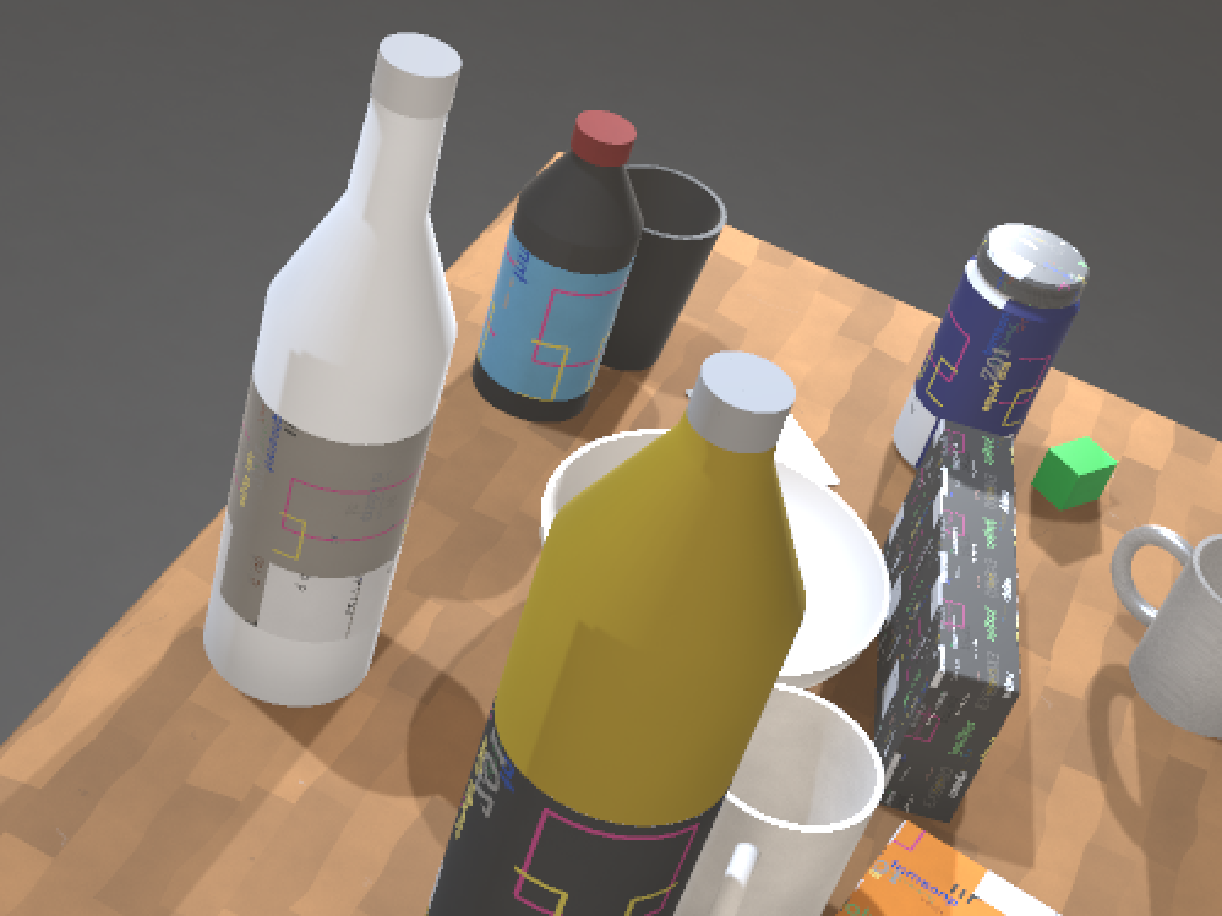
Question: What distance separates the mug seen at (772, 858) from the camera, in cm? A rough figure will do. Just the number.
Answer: 84

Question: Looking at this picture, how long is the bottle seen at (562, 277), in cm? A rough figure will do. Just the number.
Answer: 17

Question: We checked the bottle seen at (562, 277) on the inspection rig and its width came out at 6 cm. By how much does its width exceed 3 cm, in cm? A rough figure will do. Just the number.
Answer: 3

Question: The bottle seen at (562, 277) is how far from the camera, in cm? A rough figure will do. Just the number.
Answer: 104

